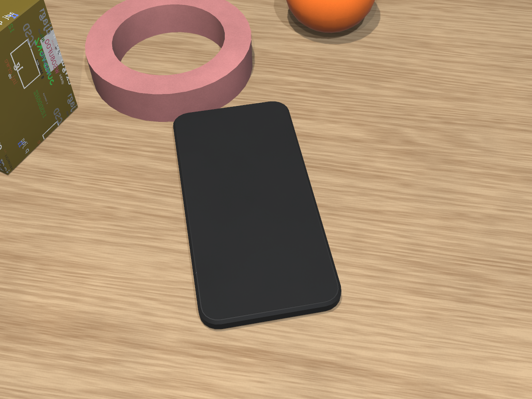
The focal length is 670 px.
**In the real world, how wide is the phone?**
Maybe 7.4 centimetres.

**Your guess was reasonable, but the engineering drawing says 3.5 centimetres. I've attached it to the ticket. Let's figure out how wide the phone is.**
I'll go with the given 3.5 centimetres.

